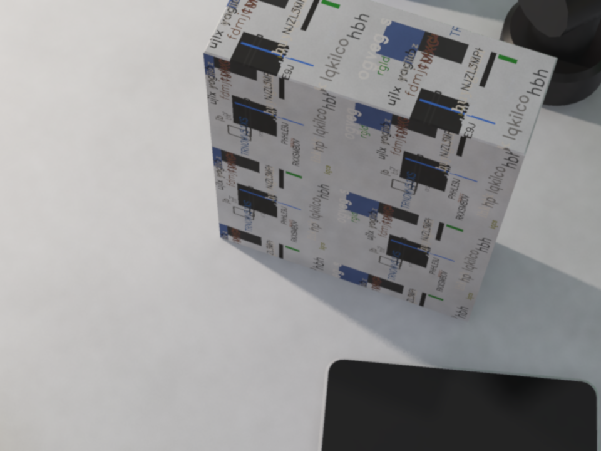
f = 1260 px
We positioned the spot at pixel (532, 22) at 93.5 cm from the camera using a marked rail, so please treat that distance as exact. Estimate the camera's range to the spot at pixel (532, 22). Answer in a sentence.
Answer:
It's 93.5 cm, as stated.
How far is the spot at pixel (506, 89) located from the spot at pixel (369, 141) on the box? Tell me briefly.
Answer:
8.6 cm
